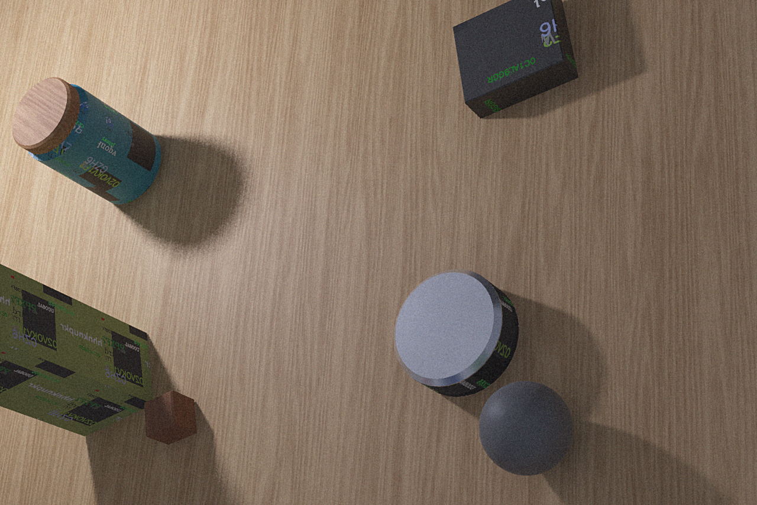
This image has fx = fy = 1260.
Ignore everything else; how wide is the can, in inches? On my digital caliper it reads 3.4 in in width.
The can has a width of 3.4 in.
